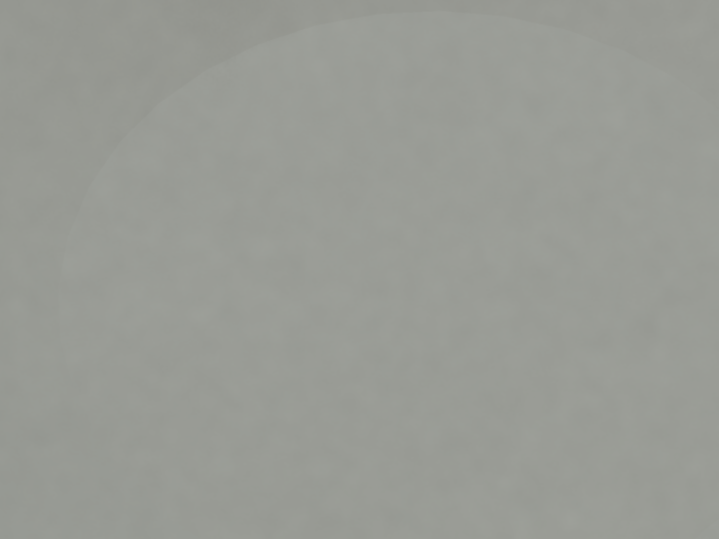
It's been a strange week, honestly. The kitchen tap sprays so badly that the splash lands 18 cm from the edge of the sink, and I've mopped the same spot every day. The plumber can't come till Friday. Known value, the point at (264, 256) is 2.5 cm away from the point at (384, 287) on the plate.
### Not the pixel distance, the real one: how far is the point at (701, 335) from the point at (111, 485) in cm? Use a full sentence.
The distance from the point at (701, 335) to the point at (111, 485) is 12 cm.

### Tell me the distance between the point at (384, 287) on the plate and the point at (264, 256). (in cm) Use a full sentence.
Taking depth into account, the point at (384, 287) on the plate and the point at (264, 256) are 2.5 cm apart.

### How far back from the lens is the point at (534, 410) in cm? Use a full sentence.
Seen from the camera, the point at (534, 410) lies at a depth of 85.8 cm.

